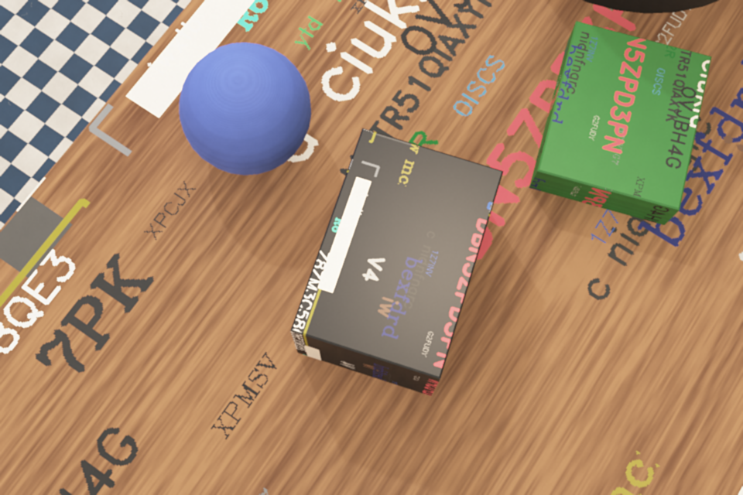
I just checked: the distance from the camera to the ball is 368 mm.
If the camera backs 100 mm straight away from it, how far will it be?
468 mm.
